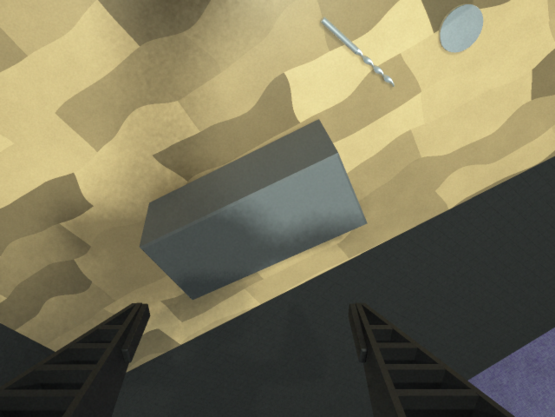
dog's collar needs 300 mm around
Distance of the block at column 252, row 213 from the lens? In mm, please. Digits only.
191
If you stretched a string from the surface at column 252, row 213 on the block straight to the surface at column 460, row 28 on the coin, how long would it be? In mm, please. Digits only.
142
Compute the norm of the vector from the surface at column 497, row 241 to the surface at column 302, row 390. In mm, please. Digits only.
241
